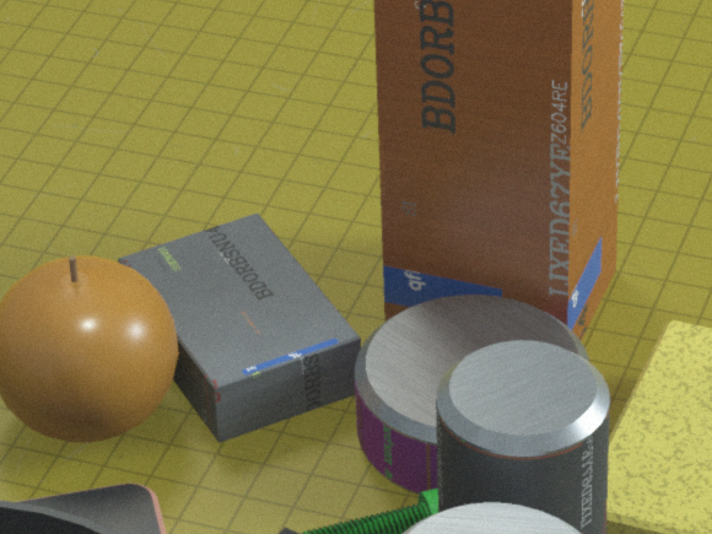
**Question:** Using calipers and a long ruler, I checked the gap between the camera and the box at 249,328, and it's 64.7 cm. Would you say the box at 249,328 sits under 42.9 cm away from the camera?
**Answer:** Nope.

